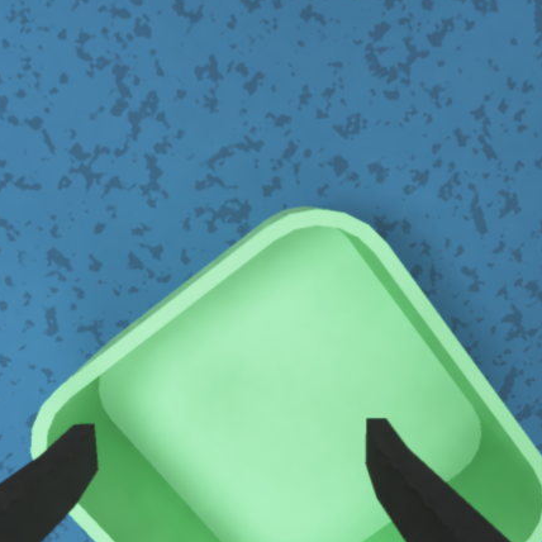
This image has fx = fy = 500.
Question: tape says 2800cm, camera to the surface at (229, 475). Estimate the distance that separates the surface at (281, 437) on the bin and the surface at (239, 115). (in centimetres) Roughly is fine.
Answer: It comes to 13cm.

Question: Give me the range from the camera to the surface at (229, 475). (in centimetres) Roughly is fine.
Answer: Roughly 22cm. The 2800cm figure must have the wrong number or unit.

